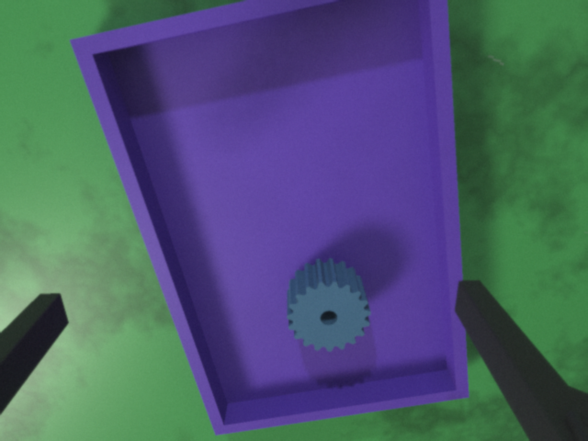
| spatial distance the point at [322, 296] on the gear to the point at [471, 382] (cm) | 9 |
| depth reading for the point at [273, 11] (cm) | 12.1 |
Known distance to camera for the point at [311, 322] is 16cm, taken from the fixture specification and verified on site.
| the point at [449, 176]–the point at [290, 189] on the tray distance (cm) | 5.3 |
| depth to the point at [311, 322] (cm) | 16 |
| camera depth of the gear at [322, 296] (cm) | 15.6 |
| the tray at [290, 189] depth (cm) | 15.8 |
